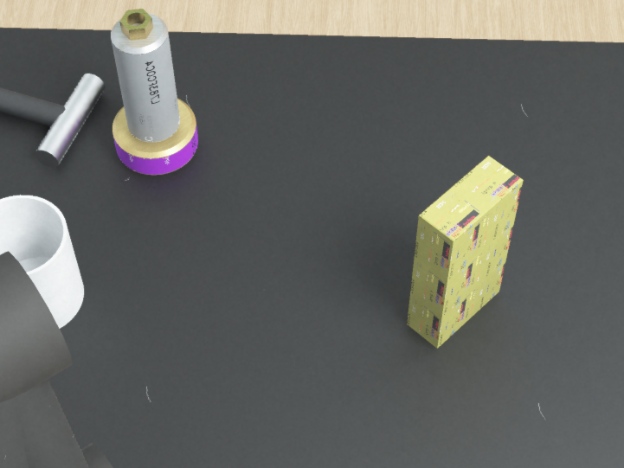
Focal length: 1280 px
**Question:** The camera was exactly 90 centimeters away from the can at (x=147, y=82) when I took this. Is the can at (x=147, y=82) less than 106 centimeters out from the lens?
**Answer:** Yep.

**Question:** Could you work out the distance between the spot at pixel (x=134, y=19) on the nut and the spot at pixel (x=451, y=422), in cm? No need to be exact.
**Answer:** 35 centimeters.

